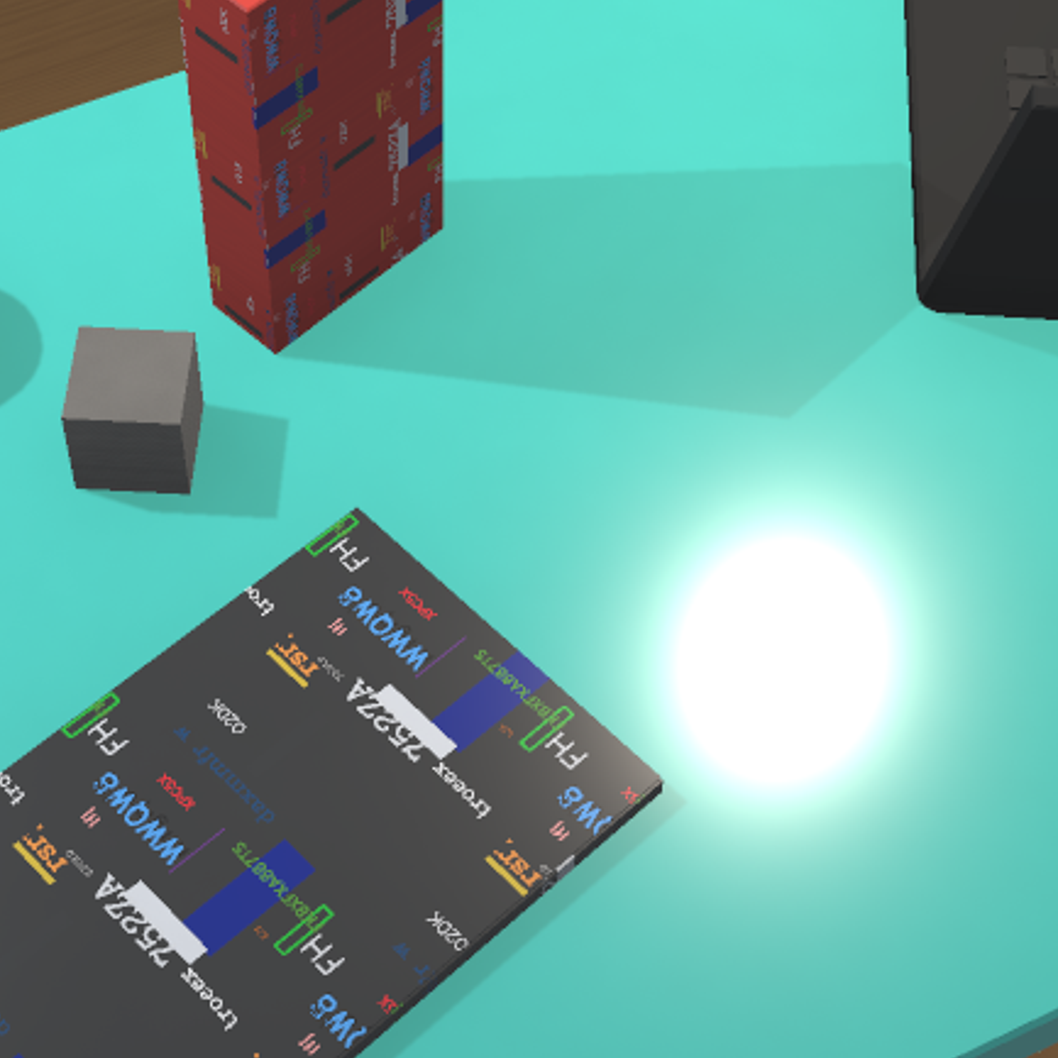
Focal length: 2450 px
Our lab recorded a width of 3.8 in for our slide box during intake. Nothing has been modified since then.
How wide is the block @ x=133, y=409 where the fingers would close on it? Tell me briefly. Roughly 1.9 in.
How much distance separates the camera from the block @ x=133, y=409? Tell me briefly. Roughly 33.8 in.
